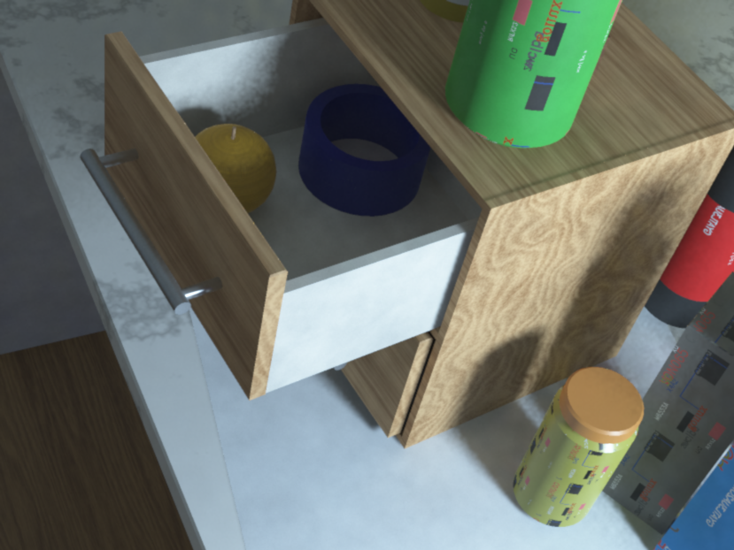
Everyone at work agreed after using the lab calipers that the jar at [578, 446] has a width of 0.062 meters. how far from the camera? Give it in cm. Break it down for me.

Actual span = 6.2 cm (from the question)
Edges: (538, 427), (616, 467)
Span in pixels = √((616 − 538)² + (467 − 427)²) = 88 px
Focal length ≈ 1150 px
Distance = focal length × actual span ÷ span in pixels = 1150 × 6.2 ÷ 88 = 81.0 cm
